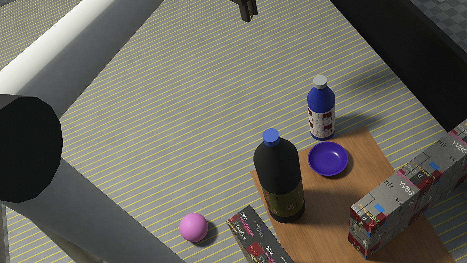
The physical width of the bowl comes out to 0.096 m.
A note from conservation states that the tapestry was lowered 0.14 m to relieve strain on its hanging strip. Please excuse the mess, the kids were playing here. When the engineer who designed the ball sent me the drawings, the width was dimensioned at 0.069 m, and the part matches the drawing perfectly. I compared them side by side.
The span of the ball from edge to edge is 0.069 m.
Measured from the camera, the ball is 1.055 m away.
